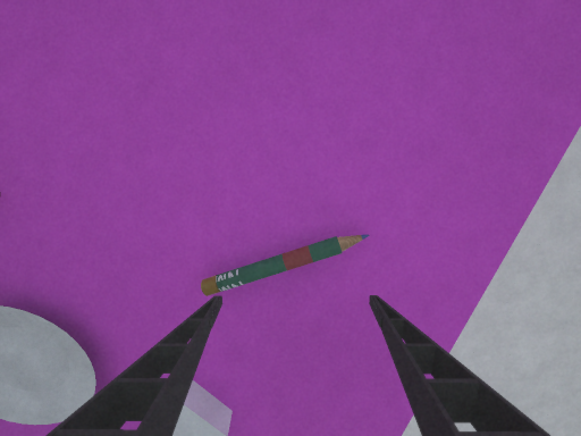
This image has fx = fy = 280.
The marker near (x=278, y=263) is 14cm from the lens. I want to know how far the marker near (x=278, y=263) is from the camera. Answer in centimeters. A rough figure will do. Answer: 14cm
